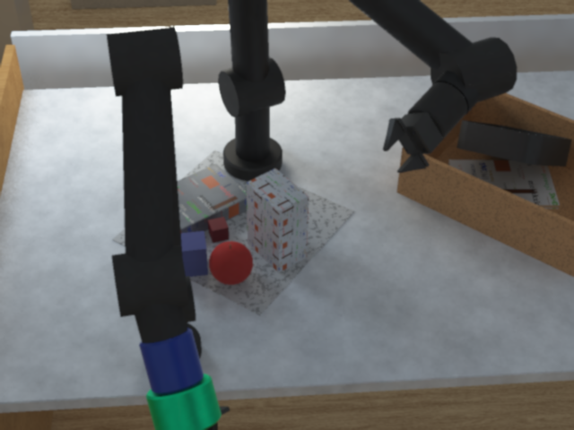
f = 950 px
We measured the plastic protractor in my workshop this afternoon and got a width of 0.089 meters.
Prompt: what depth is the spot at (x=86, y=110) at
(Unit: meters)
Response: approximately 2.2 meters

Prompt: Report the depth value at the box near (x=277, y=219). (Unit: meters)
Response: approximately 1.7 meters

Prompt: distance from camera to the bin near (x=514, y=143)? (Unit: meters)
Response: approximately 1.9 meters

